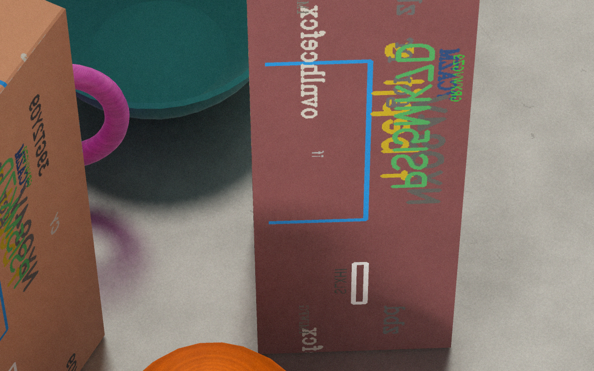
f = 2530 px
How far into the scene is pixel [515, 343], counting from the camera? 100.8 centimetres
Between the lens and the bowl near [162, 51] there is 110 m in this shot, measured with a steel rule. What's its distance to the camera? I think there's been a mix-up: it looks like 109.3 centimetres, not 110 m.
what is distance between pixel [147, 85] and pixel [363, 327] 16.1 centimetres
